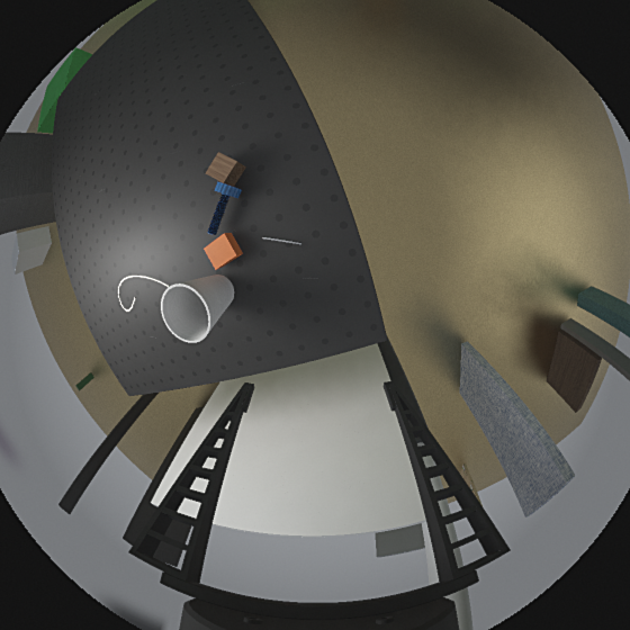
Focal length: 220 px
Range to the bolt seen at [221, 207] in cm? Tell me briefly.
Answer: I'd say 27.6 centimetres.
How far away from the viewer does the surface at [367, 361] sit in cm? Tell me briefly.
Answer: I'd say 79.8 centimetres.
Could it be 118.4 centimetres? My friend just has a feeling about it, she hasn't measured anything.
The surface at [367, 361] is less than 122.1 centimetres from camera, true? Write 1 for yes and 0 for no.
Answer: 1
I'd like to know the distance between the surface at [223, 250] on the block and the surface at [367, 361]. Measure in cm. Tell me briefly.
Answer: About 65.3 centimetres, straight-line.
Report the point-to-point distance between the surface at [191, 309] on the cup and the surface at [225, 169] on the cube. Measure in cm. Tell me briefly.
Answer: The distance is about 21.5 centimetres.
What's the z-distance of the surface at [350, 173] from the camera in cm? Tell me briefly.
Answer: It's roughly 94.3 centimetres from the lens.
